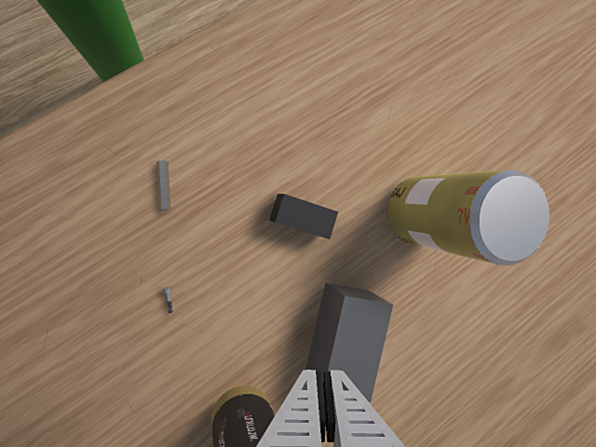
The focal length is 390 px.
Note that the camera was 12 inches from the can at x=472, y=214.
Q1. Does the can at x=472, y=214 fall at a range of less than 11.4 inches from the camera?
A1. no

